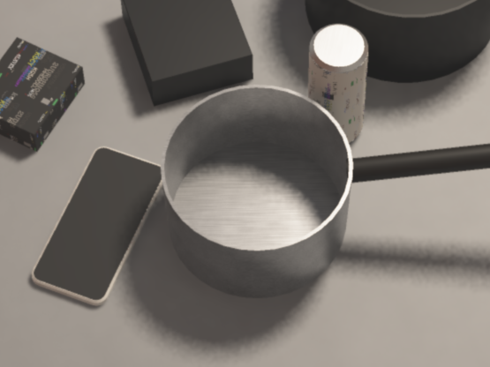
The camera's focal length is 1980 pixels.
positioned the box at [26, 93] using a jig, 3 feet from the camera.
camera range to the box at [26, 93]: 3 feet
